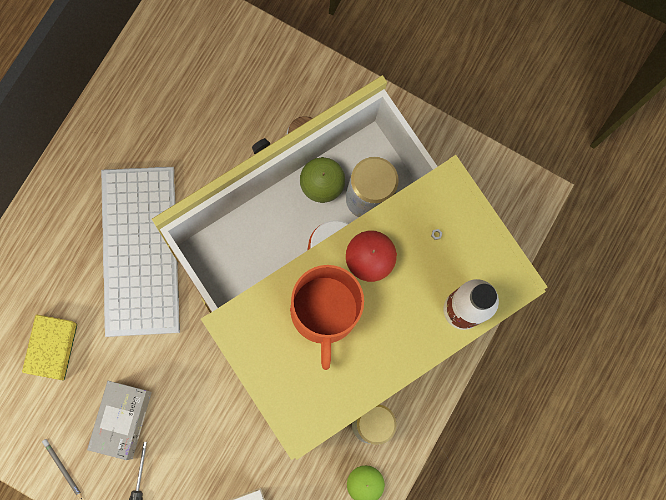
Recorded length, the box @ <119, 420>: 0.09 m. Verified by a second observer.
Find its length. 0.09 m
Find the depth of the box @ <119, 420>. ~1.31 m
